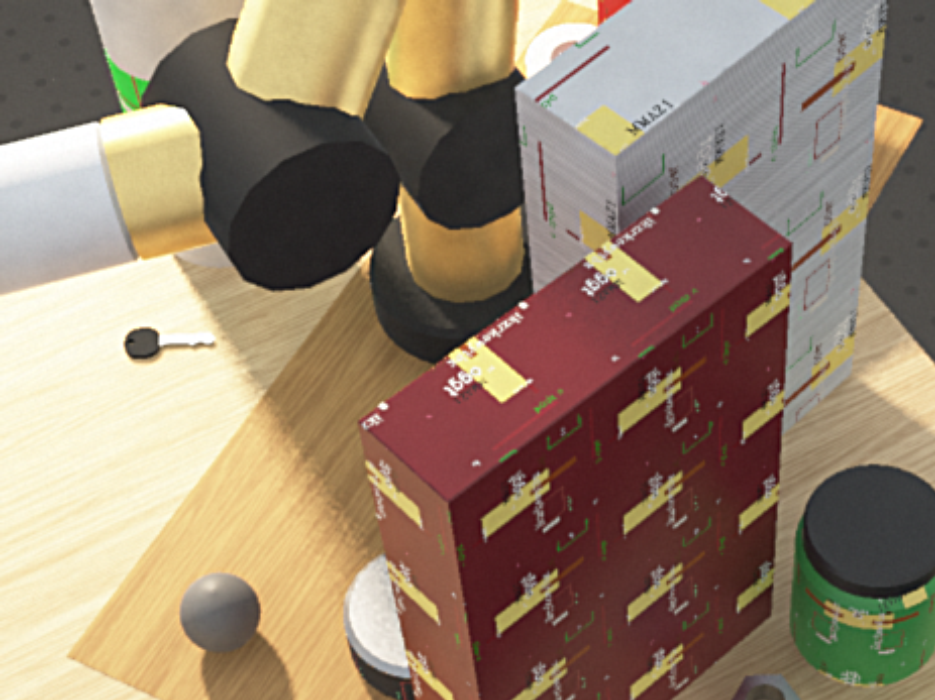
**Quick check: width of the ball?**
Roughly 4.1 centimetres.

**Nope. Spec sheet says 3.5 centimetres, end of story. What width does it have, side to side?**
3.5 centimetres.

